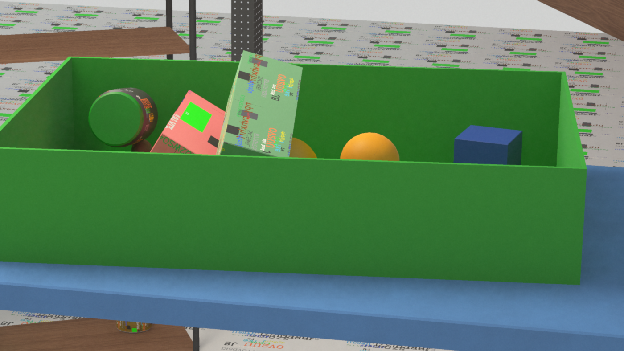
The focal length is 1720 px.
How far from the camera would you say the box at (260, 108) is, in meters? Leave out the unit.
1.82
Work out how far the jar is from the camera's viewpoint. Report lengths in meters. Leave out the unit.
1.96
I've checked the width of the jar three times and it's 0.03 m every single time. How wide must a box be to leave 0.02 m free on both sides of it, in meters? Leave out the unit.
0.07
